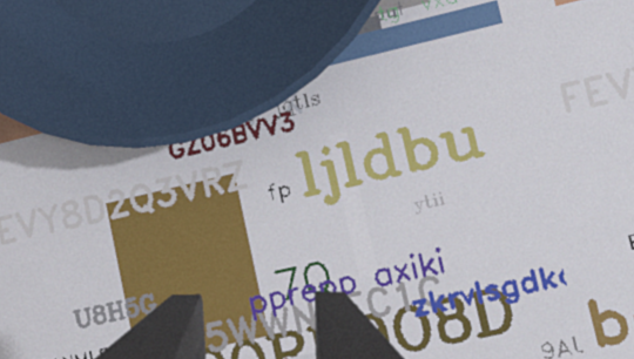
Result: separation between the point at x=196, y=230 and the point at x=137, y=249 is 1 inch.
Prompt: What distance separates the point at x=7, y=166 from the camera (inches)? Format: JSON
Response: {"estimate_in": 12.5}

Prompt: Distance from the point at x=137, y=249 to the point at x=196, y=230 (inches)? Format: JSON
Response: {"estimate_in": 1}

